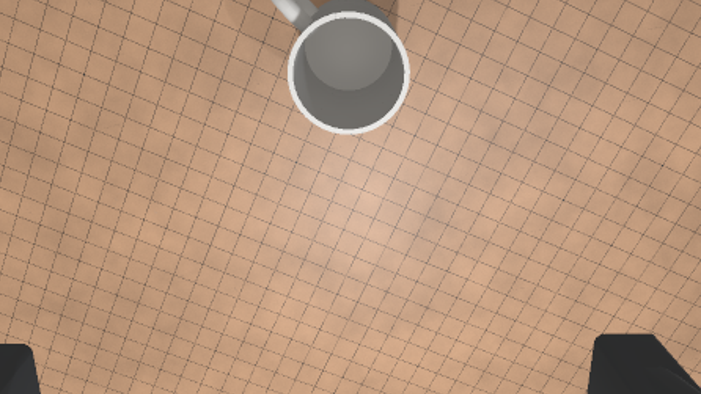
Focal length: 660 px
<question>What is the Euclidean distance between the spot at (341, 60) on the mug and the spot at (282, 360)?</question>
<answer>Close to 25.6 centimeters.</answer>
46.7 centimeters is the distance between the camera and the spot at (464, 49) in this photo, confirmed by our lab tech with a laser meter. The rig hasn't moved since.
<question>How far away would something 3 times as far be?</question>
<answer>That would be 140.1 centimeters.</answer>
